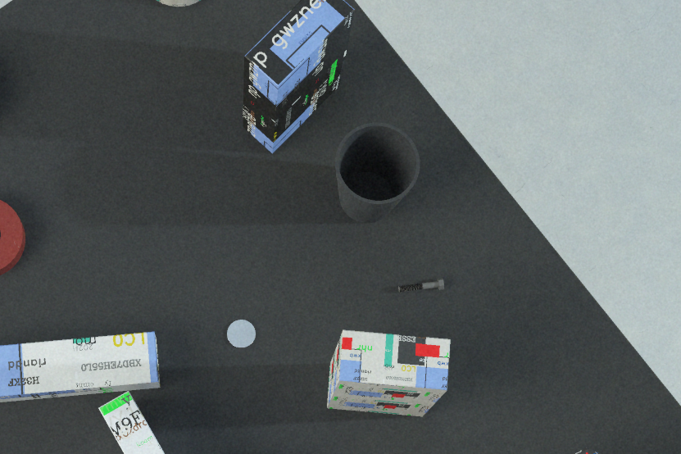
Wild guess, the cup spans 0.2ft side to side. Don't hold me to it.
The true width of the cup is 0.3ft.
